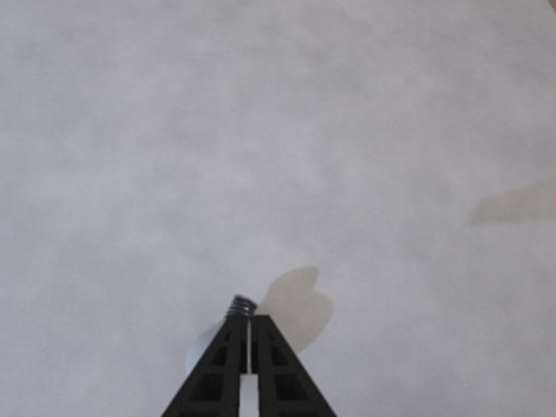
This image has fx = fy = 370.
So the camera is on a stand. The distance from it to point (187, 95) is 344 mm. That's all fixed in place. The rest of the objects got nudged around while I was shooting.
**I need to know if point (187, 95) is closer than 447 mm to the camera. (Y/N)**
Y

